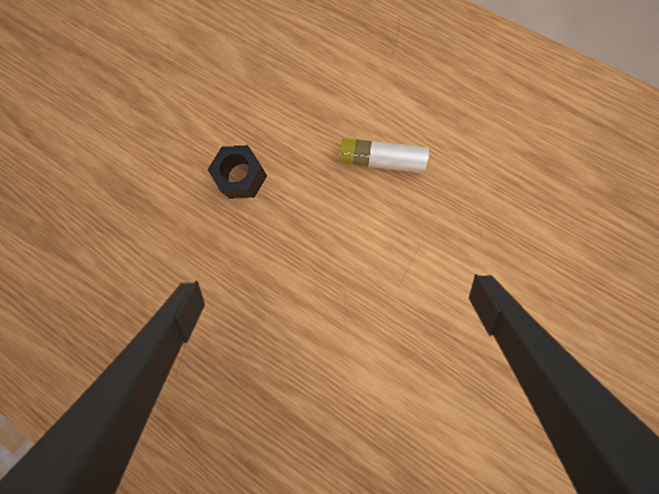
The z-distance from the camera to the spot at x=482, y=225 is 25.8 cm.
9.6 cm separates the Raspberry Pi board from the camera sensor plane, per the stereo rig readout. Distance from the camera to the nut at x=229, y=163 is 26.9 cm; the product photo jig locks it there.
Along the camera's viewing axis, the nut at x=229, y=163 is 26.9 cm out.
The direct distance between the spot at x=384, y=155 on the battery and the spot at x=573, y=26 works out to 59.9 cm.
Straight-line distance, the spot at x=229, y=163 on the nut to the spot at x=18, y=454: 144.1 cm.
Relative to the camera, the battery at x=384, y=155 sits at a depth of 25.1 cm.
